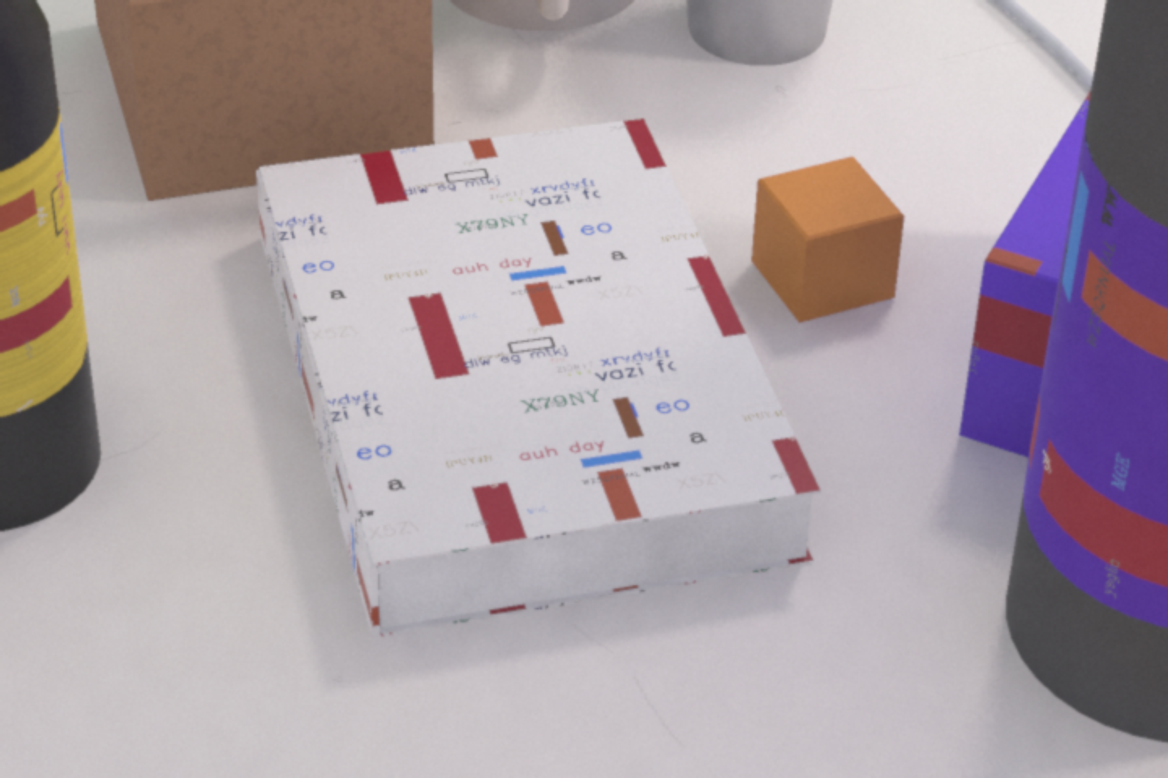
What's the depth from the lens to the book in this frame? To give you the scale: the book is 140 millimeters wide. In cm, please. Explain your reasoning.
Physical size ≈ 14.0 cm, as given
Edge pixels: (307, 403), (744, 330)
Apparent size = √((744 - 307)² + (403 - 330)²) = 443 px
Focal length ≈ 2770 px
Depth = focal length × physical size / apparent size = 2770 × 14.0 / 443 = 87.5 cm
